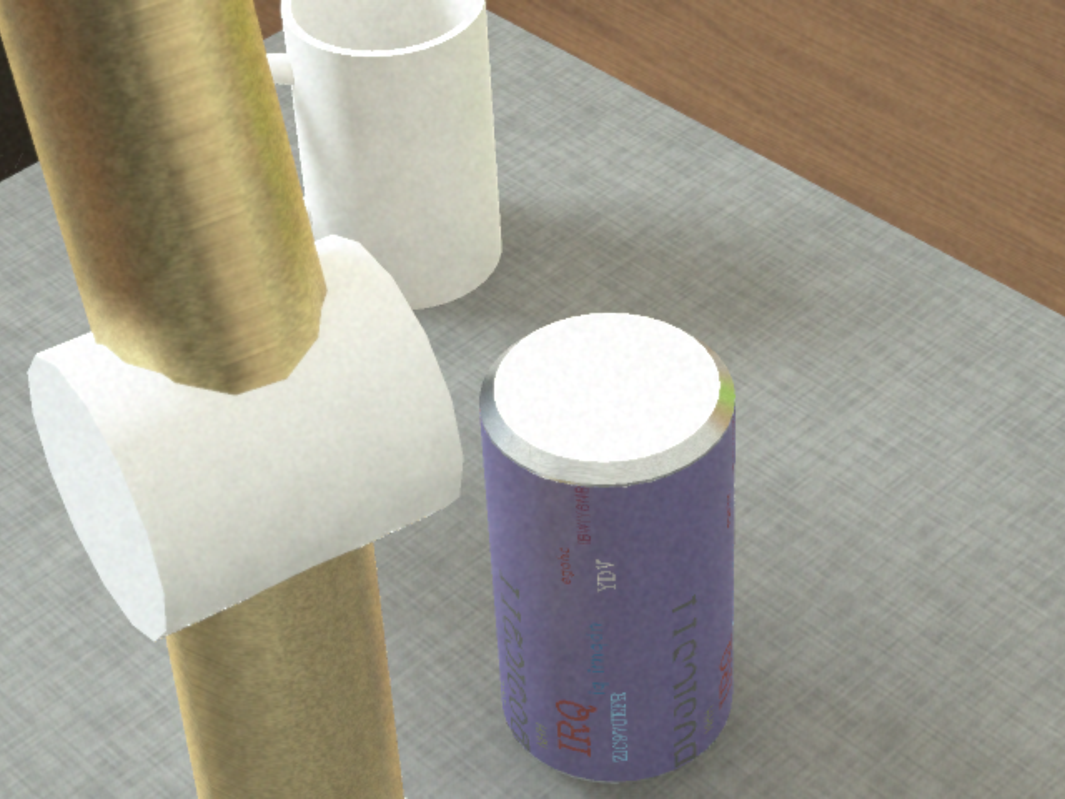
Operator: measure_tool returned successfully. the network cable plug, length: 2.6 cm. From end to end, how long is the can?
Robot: It's about 13.3 cm long.
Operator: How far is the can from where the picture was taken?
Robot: 64.8 cm from the camera.
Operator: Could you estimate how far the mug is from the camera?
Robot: Looks like 82.8 cm.
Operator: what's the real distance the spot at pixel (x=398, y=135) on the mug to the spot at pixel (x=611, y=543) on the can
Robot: 22.6 cm
